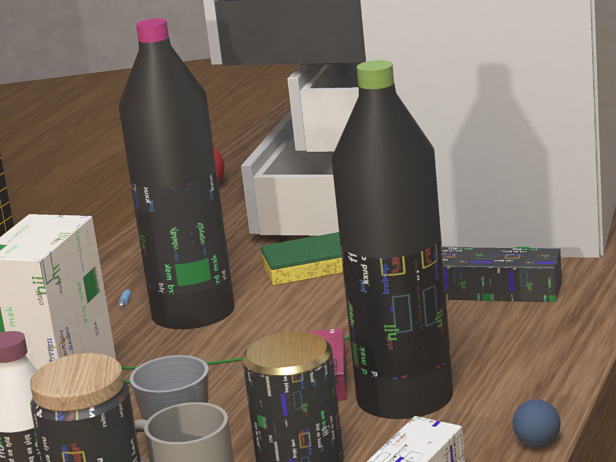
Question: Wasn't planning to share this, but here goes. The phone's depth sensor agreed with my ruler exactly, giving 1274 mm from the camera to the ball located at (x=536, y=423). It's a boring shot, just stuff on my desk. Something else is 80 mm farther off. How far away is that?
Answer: It works out to 1354 mm.

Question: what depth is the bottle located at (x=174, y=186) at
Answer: Depth: 1524 mm.

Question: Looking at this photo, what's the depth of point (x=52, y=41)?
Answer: It's 4925 mm away.

